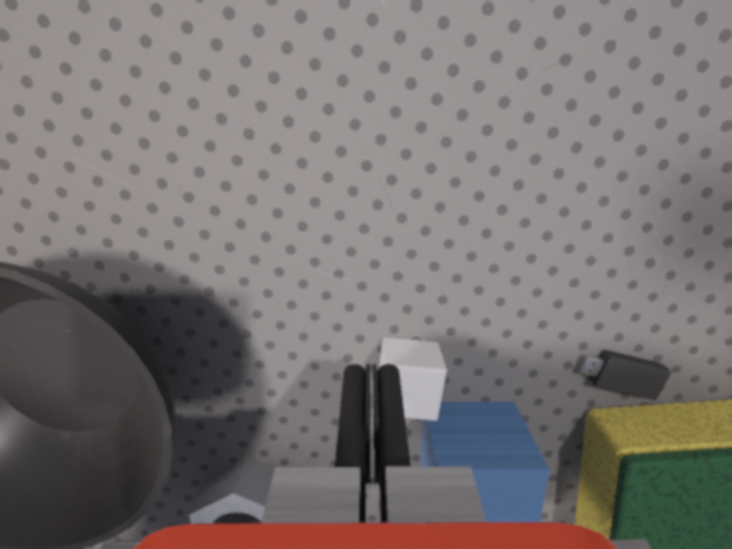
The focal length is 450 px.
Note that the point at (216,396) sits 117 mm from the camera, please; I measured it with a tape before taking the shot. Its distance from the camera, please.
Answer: 117 mm.
